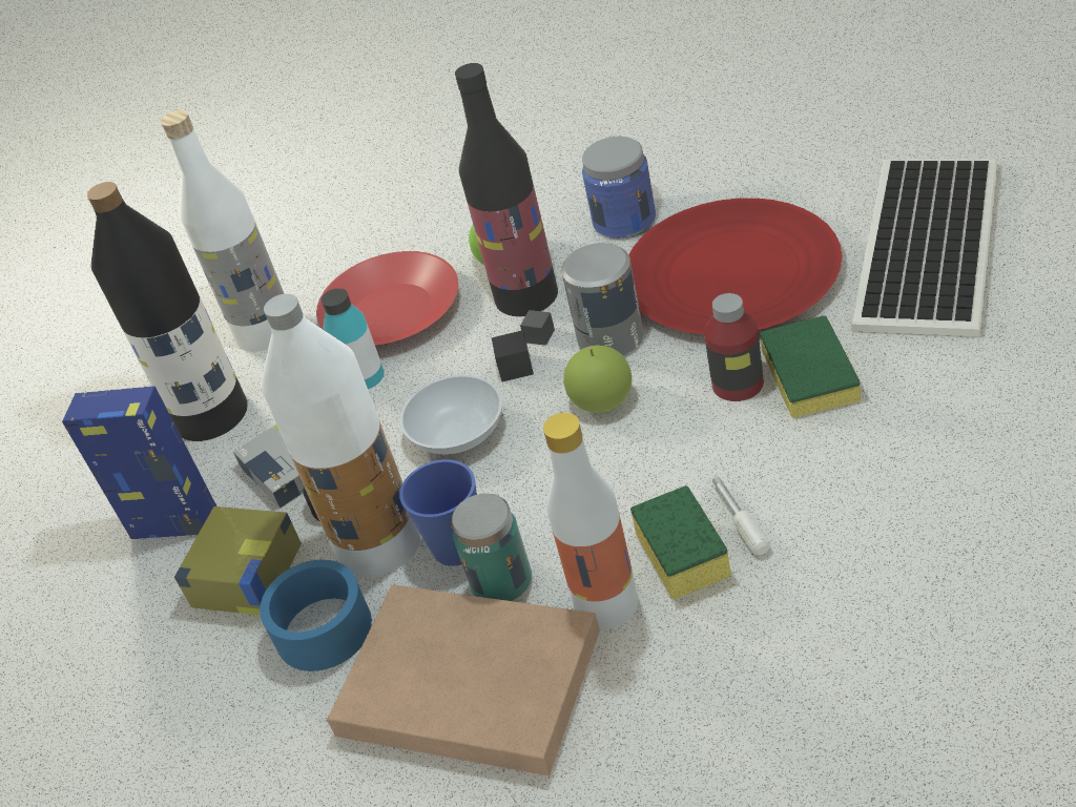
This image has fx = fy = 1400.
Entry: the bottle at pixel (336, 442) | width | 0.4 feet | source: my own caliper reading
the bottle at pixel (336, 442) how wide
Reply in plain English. 0.4 feet
